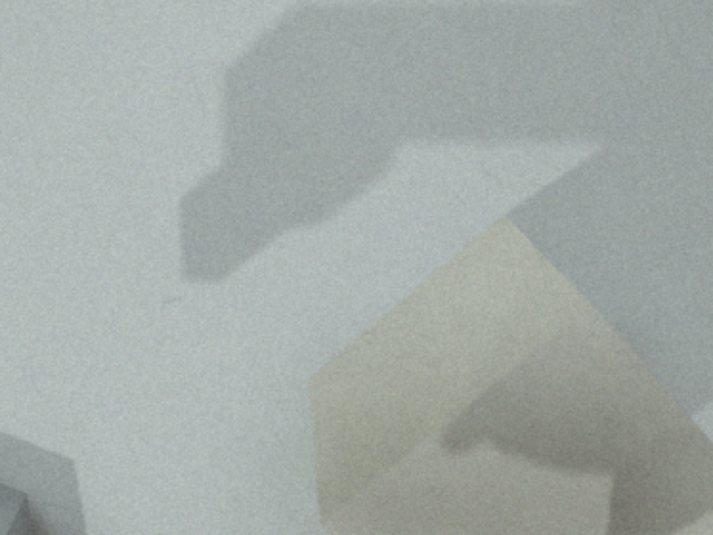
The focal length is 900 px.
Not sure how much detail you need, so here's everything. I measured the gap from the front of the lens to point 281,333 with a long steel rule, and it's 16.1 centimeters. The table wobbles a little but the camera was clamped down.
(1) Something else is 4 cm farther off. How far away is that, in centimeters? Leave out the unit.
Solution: 20.1
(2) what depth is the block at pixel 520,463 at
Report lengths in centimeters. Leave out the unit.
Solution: 12.1
